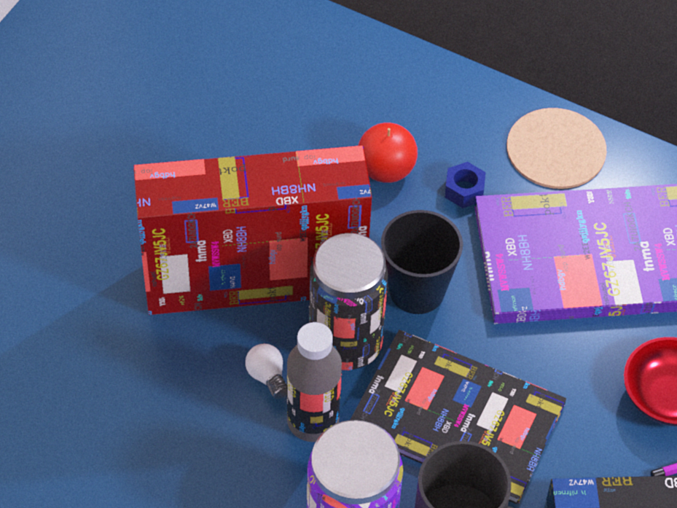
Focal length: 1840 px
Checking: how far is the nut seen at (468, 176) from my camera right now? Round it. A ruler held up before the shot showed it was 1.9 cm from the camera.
1.9 cm can't be right. It looks like about 1.9 metres.
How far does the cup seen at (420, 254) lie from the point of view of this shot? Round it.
approx. 1.8 metres
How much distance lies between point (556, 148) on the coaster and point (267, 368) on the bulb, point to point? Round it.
approx. 0.4 metres
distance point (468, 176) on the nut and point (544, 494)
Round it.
approx. 0.4 metres
